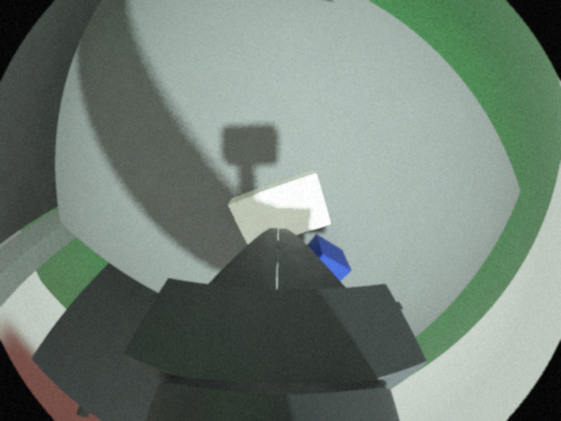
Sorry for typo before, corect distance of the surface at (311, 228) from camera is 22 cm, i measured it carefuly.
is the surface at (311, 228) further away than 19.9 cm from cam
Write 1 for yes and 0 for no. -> 1
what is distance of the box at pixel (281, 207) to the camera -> 21 cm.
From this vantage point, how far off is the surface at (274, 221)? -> 21.7 cm.
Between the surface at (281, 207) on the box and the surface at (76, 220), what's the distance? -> 45.5 cm.
